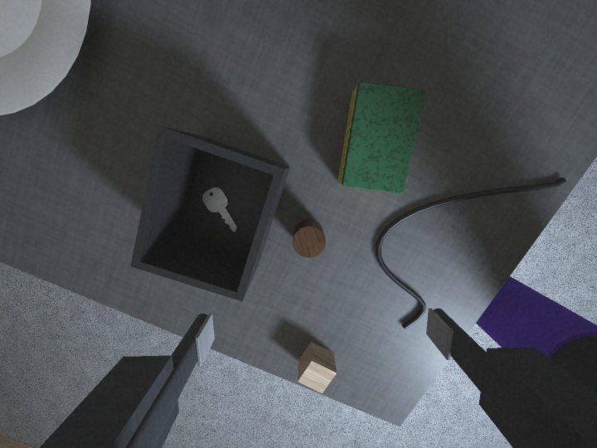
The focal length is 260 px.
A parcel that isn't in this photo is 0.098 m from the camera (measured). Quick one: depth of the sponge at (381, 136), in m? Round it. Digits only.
0.22

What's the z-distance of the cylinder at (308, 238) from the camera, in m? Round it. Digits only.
0.25

